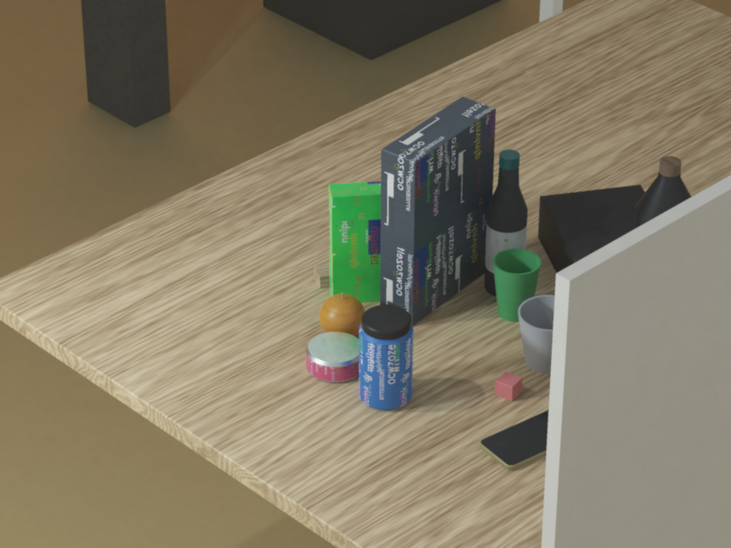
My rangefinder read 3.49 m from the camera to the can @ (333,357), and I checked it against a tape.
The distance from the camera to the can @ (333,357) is 3.49 m.
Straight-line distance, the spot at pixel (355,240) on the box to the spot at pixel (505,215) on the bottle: 0.22 m.
